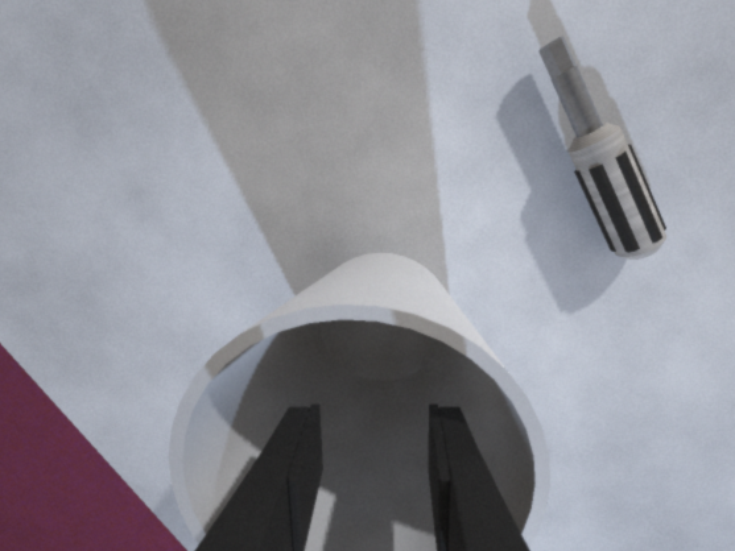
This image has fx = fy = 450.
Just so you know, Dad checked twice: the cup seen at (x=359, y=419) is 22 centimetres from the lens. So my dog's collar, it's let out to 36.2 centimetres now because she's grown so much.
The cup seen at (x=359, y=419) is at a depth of 22 centimetres.
